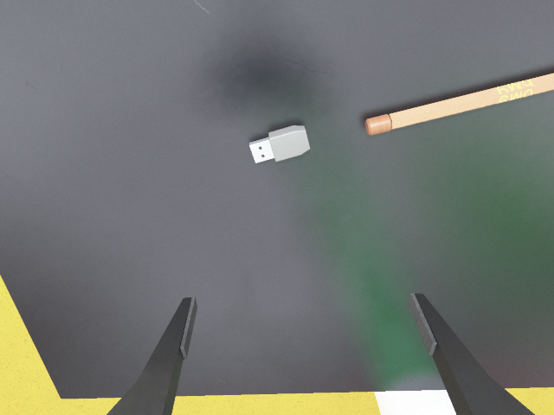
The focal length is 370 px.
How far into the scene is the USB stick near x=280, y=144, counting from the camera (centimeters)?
Roughly 20.9 centimetres.
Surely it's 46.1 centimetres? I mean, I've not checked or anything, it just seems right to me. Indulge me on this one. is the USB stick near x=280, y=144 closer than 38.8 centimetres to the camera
yes
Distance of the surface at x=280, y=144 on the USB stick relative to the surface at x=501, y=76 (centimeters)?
That's roughly 12.8 centimetres.
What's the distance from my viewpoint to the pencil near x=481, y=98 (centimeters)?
Somewhere near 20.3 centimetres.
